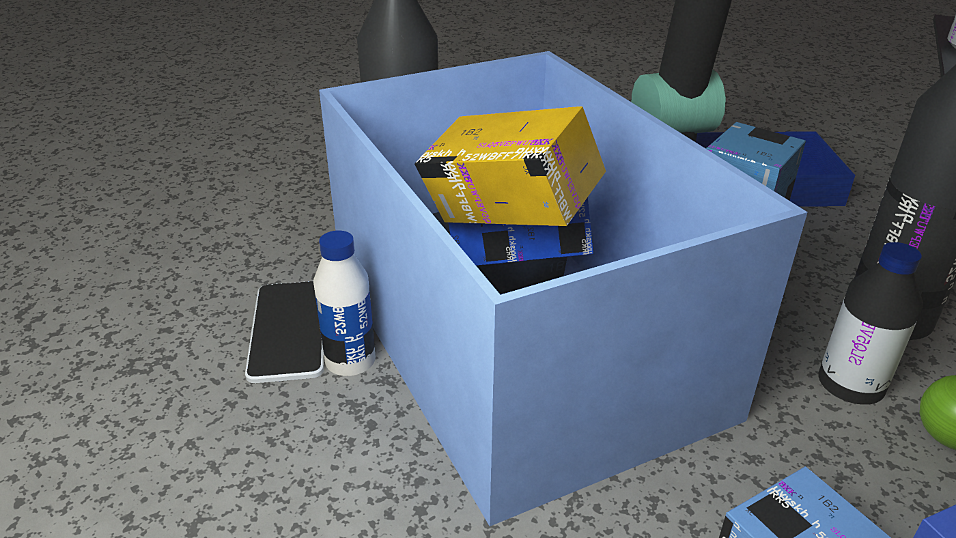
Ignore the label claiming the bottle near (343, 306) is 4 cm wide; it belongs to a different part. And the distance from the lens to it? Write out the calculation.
Physical size ≈ 4.7 cm
Opposite edges: (317, 306), (369, 299)
Size in the image = sqrt((369 - 317)^2 + (306 - 299)^2) = 52 px
Focal length ≈ 780 px
Distance from the camera = focal length * physical size / size in the image = 780 * 4.7 / 52 = 70.5 cm
